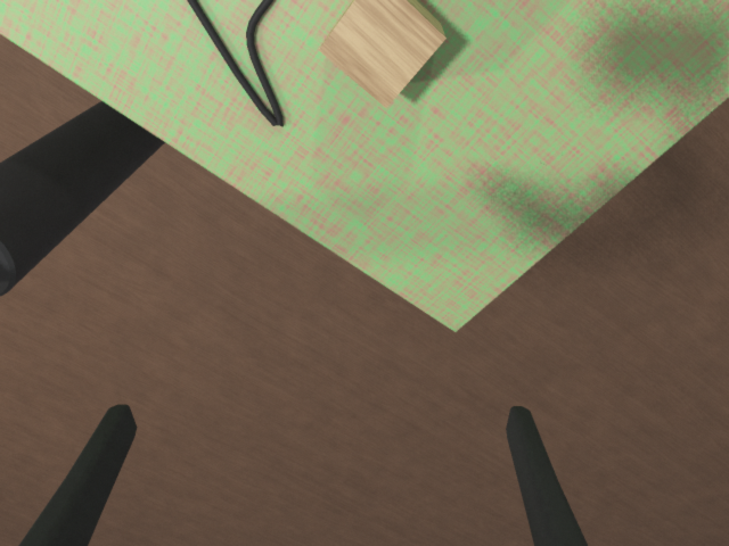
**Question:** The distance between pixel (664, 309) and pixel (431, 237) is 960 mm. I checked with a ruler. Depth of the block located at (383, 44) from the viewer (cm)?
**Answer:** 27.4 centimetres

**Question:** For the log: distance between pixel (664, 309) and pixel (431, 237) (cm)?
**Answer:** 96 centimetres

